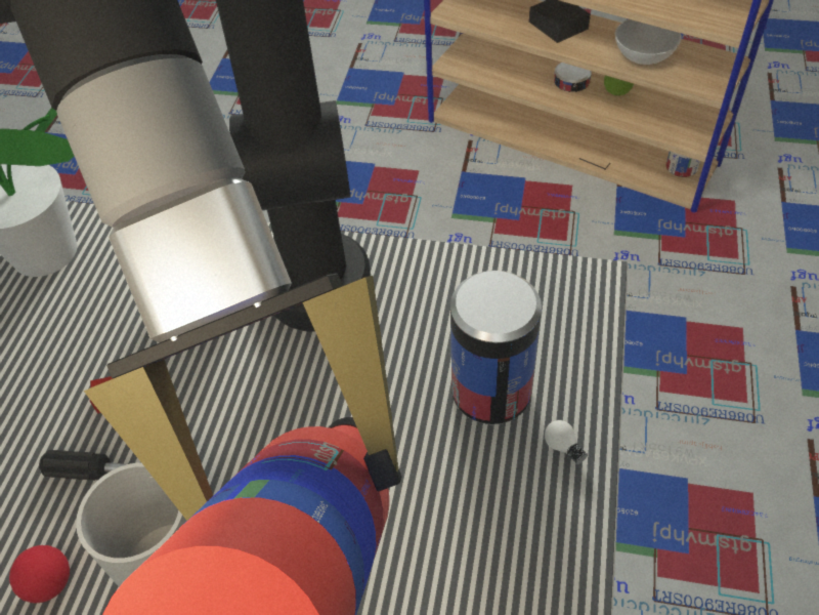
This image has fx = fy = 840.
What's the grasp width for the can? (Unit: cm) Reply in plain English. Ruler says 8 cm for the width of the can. The true width of the can is 8 centimeters.
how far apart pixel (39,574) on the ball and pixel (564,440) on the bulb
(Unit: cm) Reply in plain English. A straight line from pixel (39,574) on the ball to pixel (564,440) on the bulb would be 50.3 centimeters long.
